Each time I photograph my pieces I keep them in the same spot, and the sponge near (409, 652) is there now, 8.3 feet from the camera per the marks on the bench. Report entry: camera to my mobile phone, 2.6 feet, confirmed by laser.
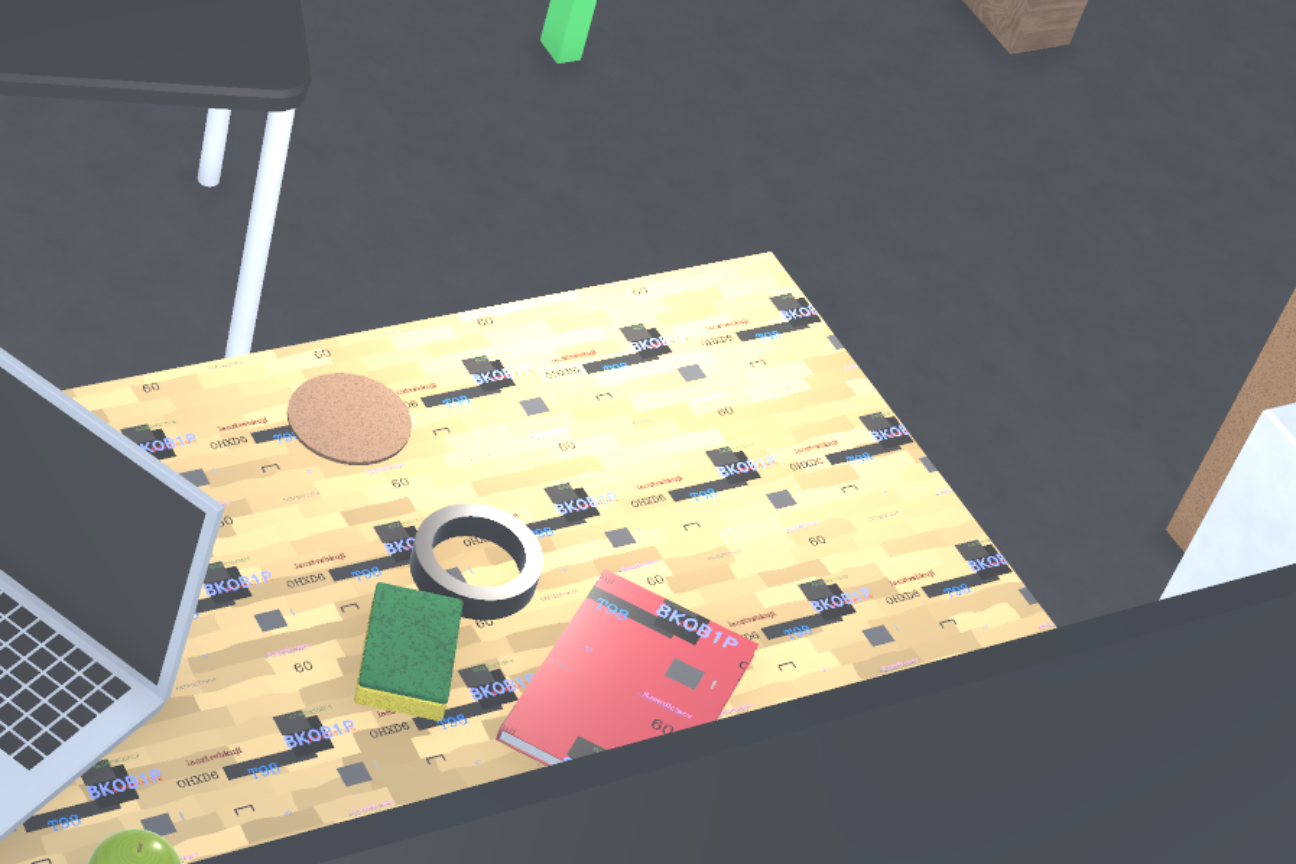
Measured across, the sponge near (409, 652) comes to 0.3 feet.
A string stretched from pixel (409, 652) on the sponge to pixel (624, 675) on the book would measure 0.7 feet.
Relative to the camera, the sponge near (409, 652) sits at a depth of 8.3 feet.
